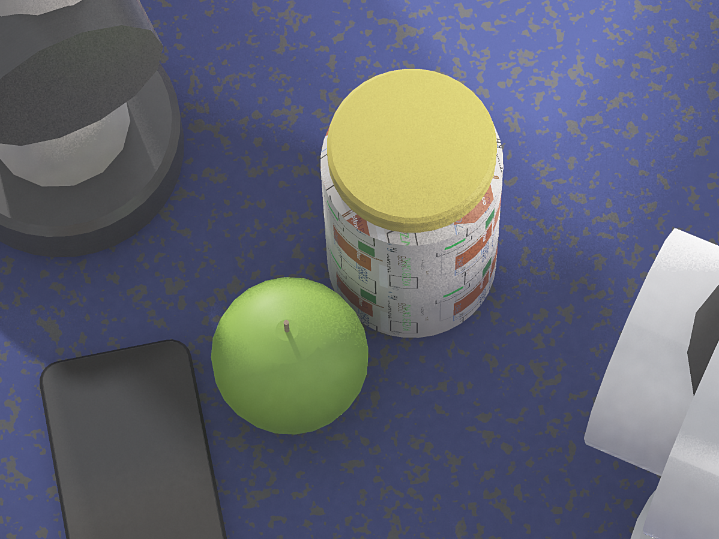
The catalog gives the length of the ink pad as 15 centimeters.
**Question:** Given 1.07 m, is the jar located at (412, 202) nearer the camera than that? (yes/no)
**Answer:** no

